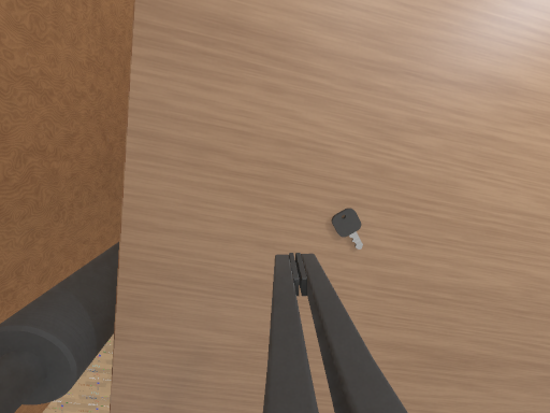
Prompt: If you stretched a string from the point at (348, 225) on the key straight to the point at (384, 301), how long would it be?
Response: Approximately 3.8 in.

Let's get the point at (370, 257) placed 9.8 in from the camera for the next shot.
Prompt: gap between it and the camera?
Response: Approximately 9.6 in.

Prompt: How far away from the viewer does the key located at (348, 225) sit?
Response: Approximately 9.1 in.

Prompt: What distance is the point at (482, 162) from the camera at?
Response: Approximately 8.9 in.

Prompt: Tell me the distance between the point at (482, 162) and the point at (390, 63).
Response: Approximately 4.9 in.

